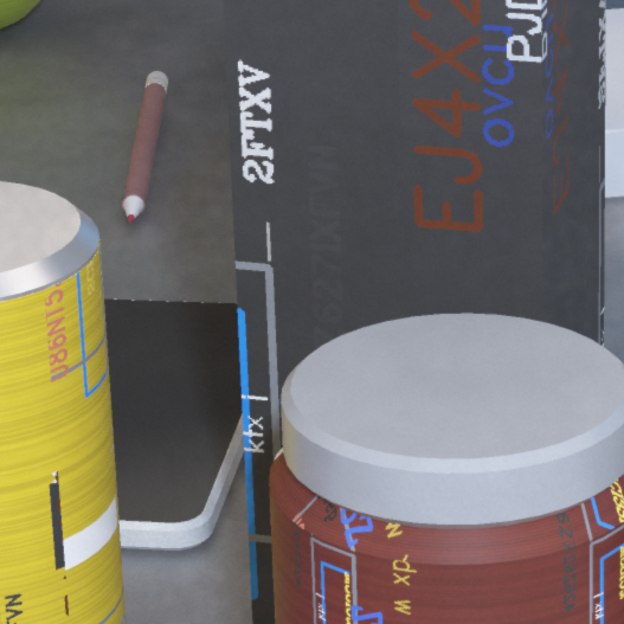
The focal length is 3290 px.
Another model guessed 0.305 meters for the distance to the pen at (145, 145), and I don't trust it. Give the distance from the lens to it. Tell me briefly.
Somewhere near 1.103 meters.
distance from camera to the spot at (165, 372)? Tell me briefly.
Around 0.939 meters.
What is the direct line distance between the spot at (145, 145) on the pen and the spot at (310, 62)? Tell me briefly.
Roughly 0.373 meters in a straight line.
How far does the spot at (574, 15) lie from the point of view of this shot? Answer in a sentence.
The spot at (574, 15) sits about 0.747 meters away.
